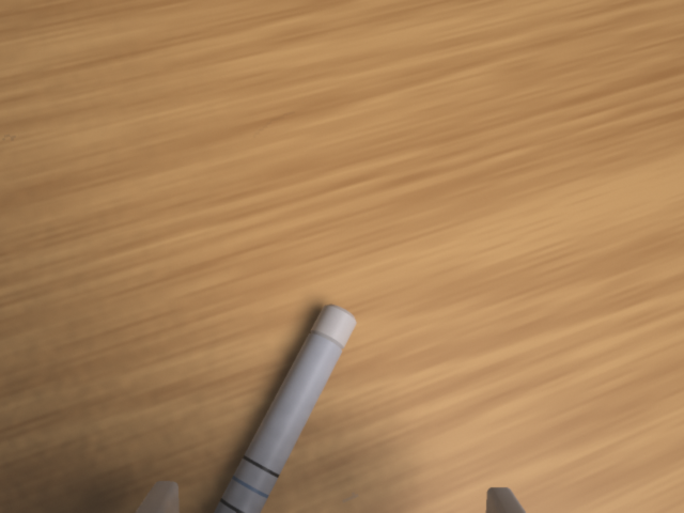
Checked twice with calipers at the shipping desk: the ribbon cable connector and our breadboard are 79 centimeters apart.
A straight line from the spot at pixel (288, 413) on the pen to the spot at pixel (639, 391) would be 10.4 centimeters long.
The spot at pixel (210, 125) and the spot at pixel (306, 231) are 4.3 centimeters apart.
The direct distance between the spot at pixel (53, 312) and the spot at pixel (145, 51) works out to 8.2 centimeters.
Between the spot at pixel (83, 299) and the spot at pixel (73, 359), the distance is 1.6 centimeters.
